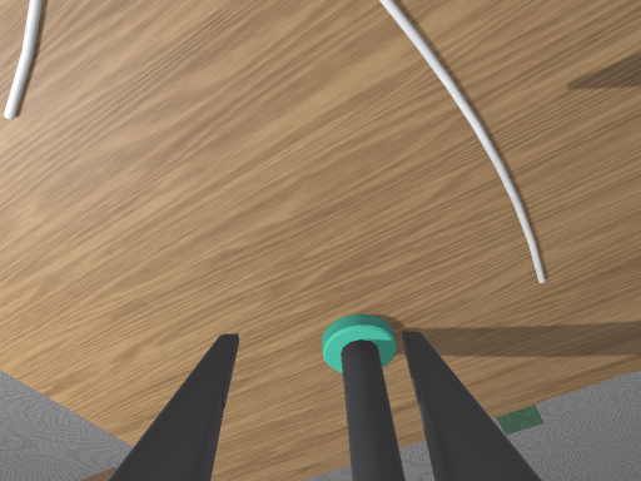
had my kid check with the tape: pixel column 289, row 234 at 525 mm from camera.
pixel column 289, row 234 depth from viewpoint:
525 mm
